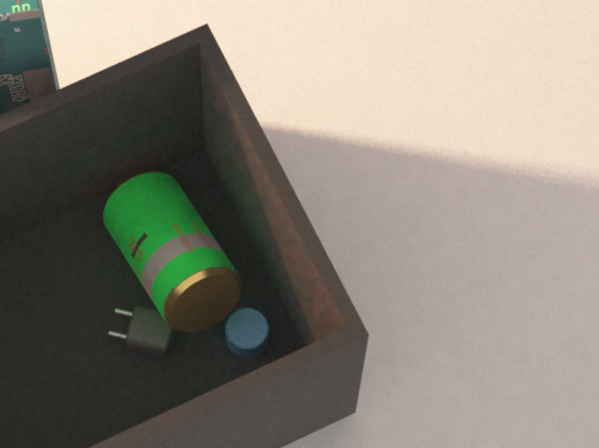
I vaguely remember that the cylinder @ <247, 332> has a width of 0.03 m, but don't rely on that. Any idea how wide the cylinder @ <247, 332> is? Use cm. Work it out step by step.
Depth ≈ 183.7 cm
Endpoints: (226, 332), (267, 332)
Size in pixels = 267 − 226 = 41 px
Focal length ≈ 2360 px
True size = depth × size in pixels ÷ focal length = 183.7 × 41 ÷ 2360 = 3.2 cm
